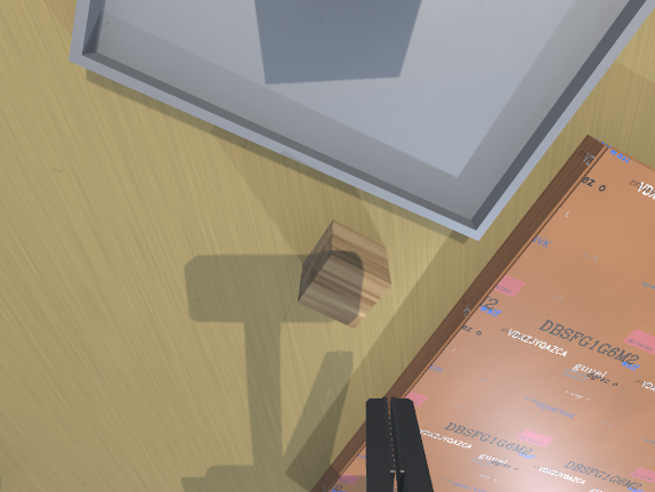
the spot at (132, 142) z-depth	152mm
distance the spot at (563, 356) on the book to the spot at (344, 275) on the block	106mm
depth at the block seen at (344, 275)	150mm
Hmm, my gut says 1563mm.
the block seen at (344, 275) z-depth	150mm
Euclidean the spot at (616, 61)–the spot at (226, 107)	123mm
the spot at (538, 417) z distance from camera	205mm
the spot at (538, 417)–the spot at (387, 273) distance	115mm
